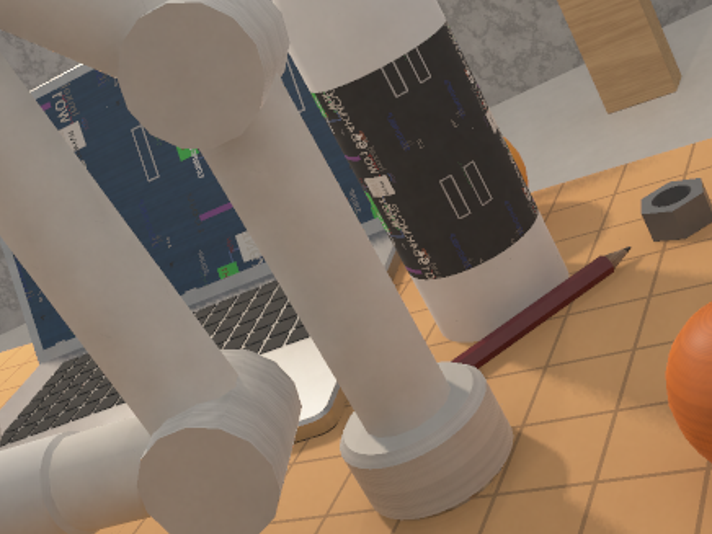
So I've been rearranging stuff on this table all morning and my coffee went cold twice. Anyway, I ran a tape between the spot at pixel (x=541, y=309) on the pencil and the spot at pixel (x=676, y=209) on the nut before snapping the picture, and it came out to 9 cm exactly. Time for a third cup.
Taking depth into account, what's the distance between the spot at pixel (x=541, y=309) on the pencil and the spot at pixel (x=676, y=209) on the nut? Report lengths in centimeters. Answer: 9
